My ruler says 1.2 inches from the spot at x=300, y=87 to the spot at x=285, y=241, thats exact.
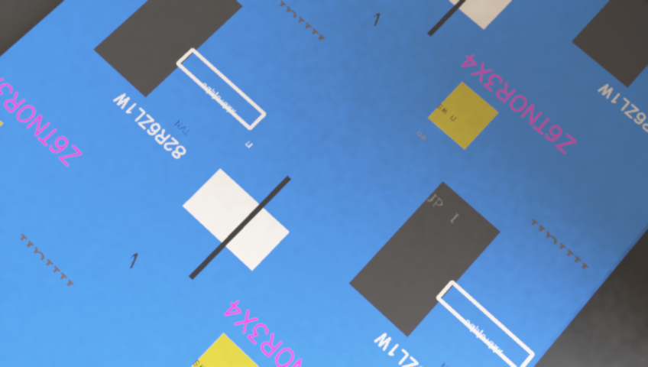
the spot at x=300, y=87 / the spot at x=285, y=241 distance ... 1.2 inches
